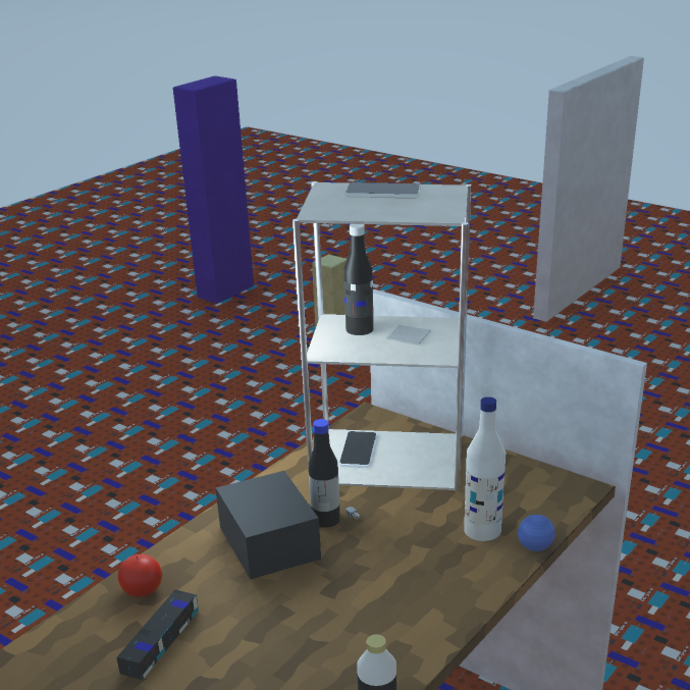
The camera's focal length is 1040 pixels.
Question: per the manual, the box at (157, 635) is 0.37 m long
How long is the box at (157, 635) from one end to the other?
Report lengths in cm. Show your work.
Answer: Real size ≈ 37.0 cm, as given
No estimate is needed, so the answer is 37.0 cm.
